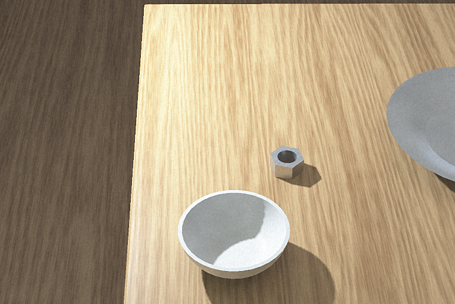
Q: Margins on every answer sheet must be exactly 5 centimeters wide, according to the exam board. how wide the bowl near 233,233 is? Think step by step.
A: Depth: about 54.0 cm
Edges: (178, 234), (289, 234)
Span in pixels = 289 - 178 = 111 px
Focal length: about 730 px
True span = depth * span in pixels / focal length = 54.0 * 111 / 730 = 8.2 cm
